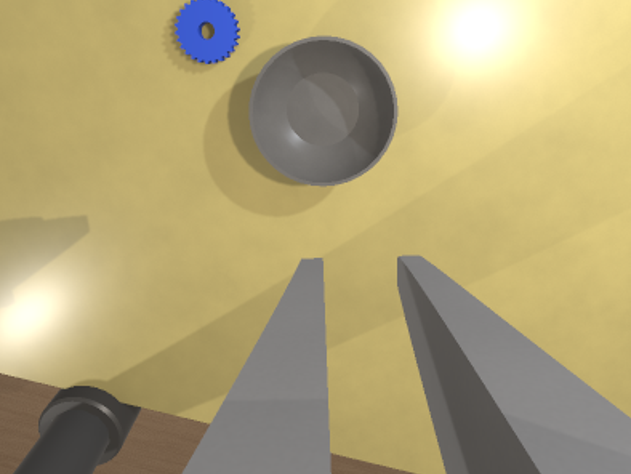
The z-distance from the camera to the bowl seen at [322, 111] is 38.2 cm.
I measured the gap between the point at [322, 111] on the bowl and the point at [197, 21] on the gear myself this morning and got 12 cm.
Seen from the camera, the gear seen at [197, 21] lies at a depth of 33.4 cm.
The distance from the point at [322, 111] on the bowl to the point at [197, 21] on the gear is 12 cm.
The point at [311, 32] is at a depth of 34.7 cm.
